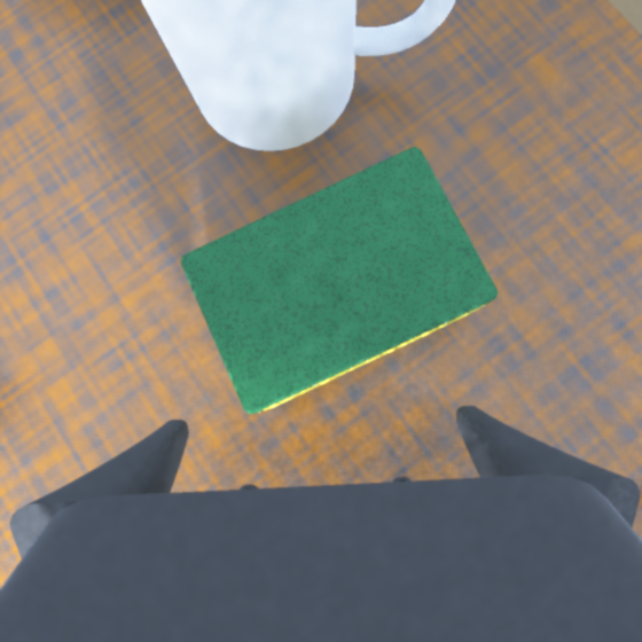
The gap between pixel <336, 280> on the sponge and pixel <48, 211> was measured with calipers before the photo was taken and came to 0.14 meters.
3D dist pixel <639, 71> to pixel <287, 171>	0.156 meters
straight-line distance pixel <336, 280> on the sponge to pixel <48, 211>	0.14 meters
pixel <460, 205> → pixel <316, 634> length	0.167 meters
